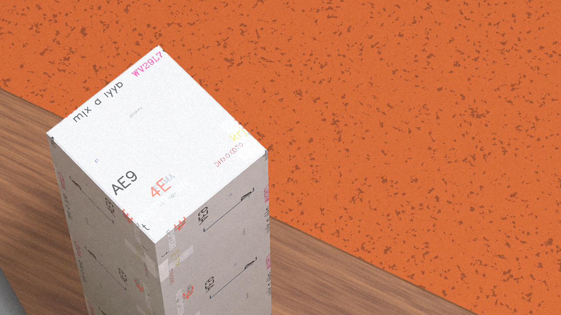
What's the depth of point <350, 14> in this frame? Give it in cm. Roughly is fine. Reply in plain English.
Seen from the camera, point <350, 14> lies at a depth of 217 centimeters.
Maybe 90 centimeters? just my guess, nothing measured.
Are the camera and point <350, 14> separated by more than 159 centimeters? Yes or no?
yes
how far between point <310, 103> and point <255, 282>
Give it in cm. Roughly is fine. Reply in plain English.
In the real scene, point <310, 103> and point <255, 282> are separated by 115 centimeters, point to point.
